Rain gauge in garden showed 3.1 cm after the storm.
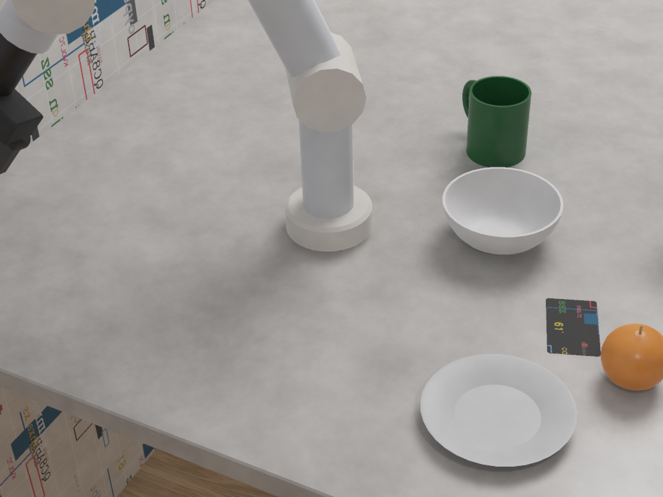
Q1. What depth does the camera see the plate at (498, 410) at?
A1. 110.5 cm.

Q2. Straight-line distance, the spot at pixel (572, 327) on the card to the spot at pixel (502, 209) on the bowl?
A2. 20.6 cm.

